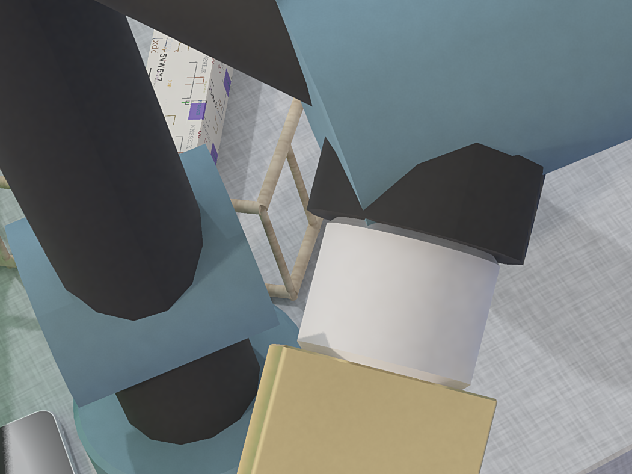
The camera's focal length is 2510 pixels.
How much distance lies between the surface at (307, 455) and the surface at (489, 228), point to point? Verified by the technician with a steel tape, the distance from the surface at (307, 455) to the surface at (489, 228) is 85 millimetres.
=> 85 millimetres.
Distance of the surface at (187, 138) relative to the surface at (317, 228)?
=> Roughly 82 millimetres.
